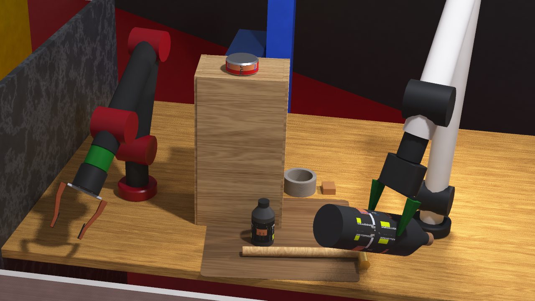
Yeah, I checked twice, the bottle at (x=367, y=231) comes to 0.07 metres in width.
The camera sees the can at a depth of 1.81 metres.
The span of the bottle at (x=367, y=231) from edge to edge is 0.07 metres.
